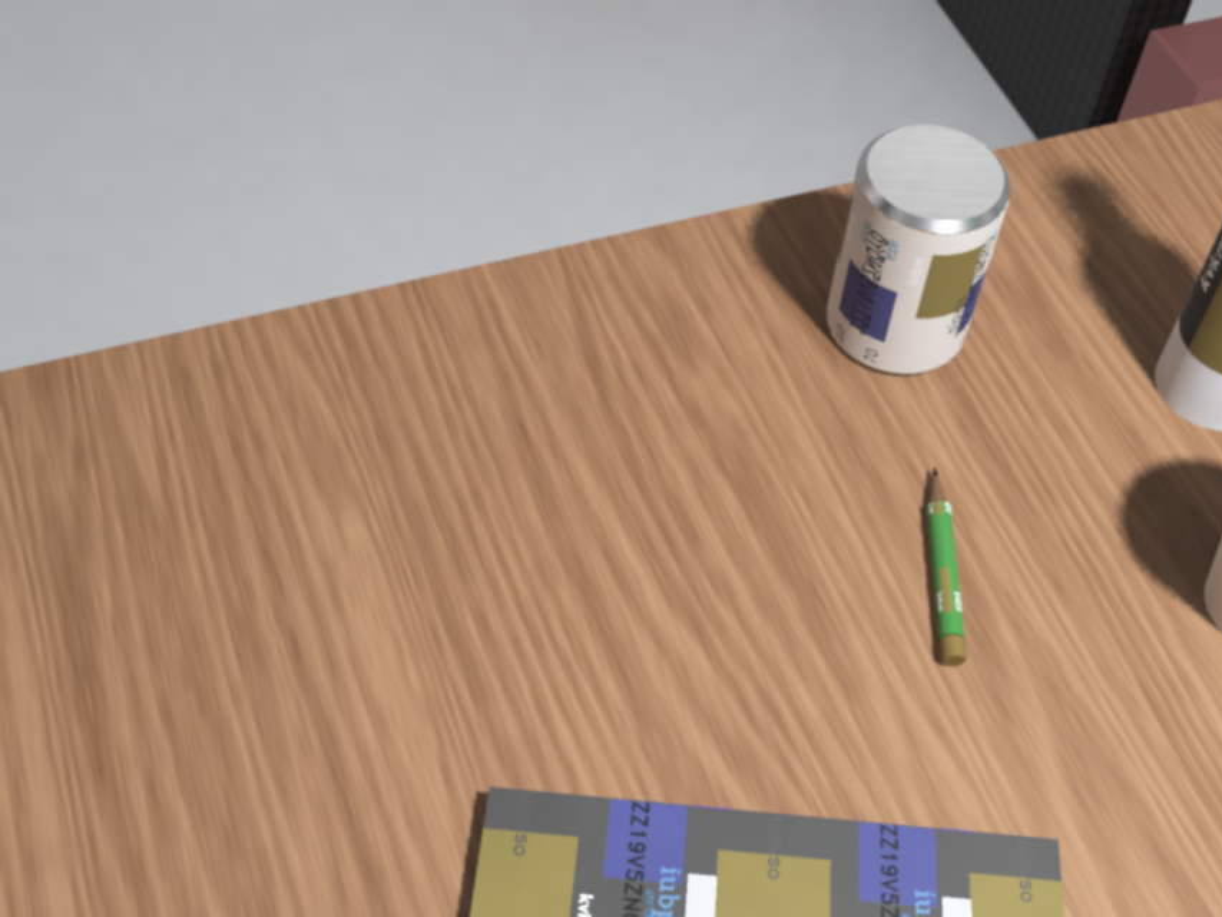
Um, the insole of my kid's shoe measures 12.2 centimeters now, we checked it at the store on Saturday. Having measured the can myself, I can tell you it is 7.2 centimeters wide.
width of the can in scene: 7.2 centimeters
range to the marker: 75.4 centimeters
